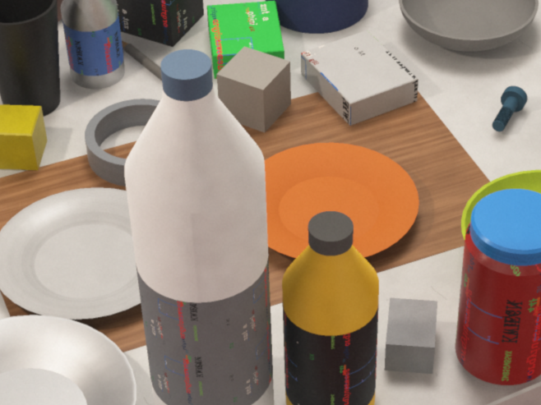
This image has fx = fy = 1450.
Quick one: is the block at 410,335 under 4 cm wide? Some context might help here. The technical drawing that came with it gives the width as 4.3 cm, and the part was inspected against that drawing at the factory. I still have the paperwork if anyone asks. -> no
